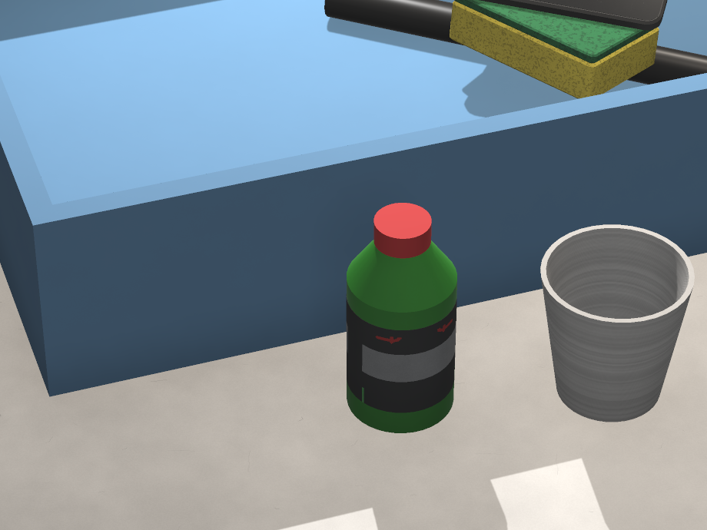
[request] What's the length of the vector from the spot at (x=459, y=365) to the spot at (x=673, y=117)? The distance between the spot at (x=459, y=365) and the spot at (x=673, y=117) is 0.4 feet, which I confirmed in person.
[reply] 0.4 feet
